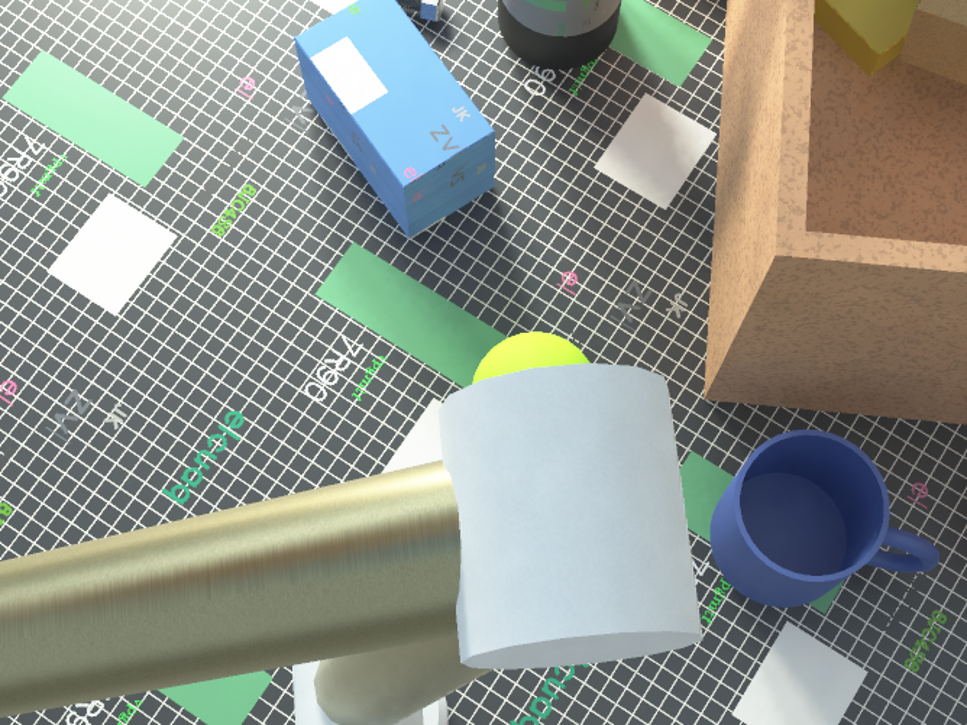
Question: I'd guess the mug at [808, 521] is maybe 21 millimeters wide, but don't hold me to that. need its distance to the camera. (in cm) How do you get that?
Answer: True size ≈ 9.9 cm
Edges: (712, 541), (886, 493)
Size in the image = √((886 − 712)² + (541 − 493)²) = 180 px
Focal length ≈ 1470 px
Depth = focal length × true size / size in the image = 1470 × 9.9 / 180 = 80.8 cm
